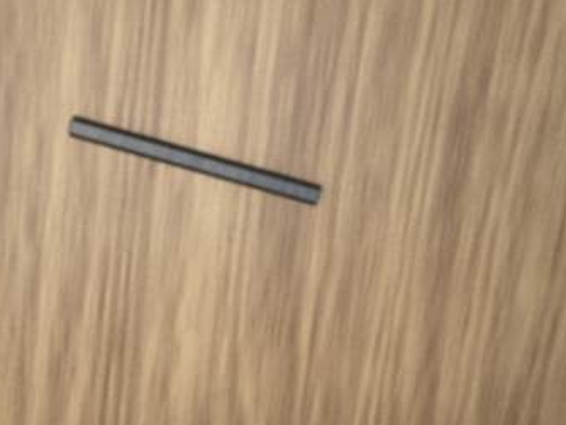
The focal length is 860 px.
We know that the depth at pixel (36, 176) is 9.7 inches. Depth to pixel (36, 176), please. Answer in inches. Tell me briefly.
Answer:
That's 9.7 inches.
